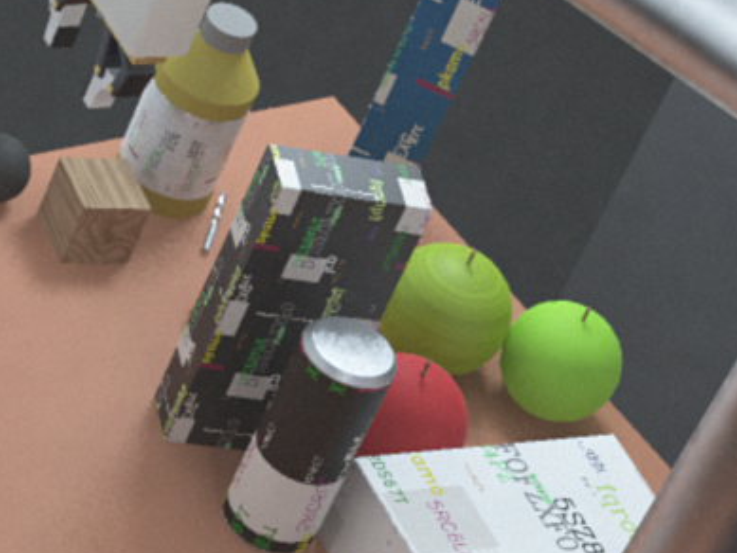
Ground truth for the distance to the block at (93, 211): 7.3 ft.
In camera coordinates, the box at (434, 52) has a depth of 7.6 ft.
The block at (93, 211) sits 7.3 ft from the camera.
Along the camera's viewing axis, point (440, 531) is 6.9 ft out.
